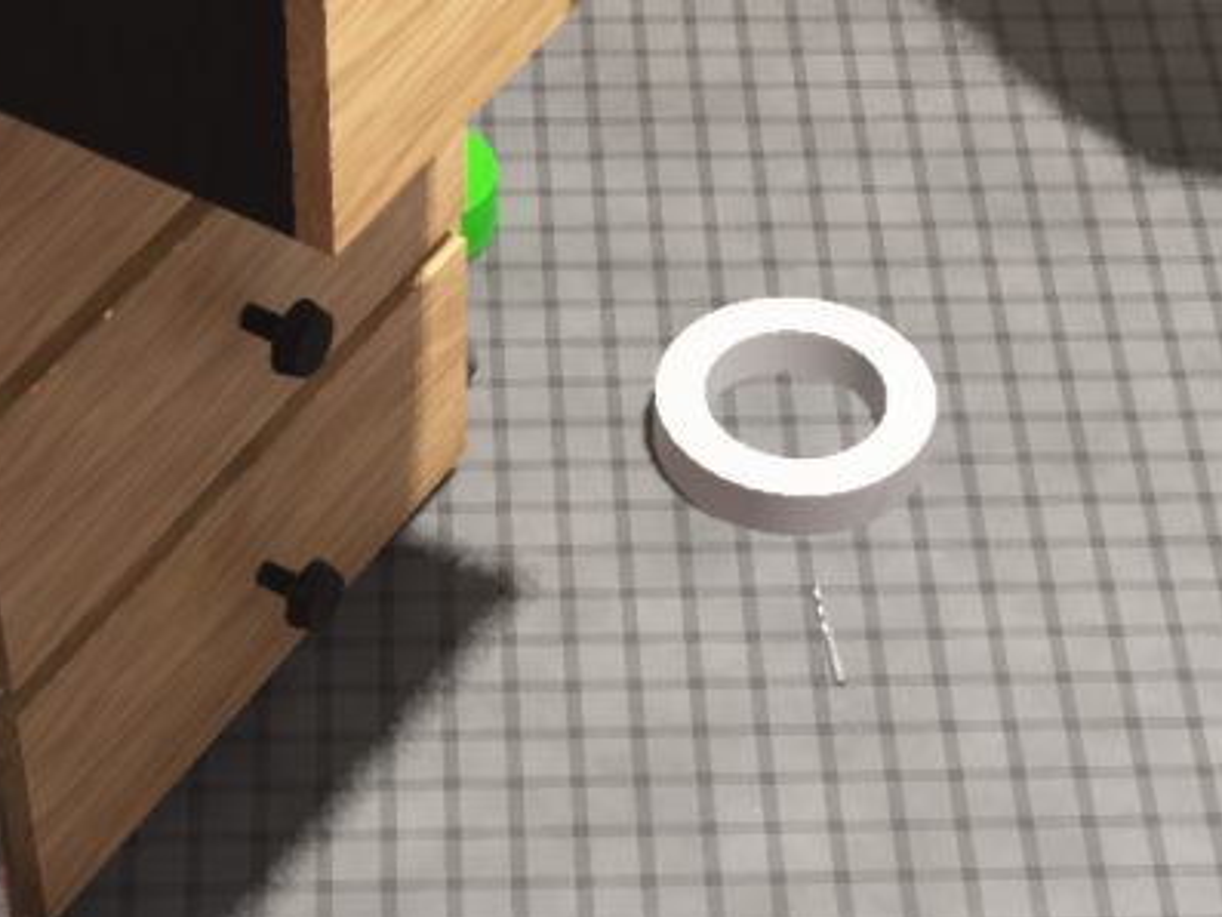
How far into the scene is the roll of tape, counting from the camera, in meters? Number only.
1.37
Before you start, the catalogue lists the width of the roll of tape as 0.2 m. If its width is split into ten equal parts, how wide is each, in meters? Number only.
0.02
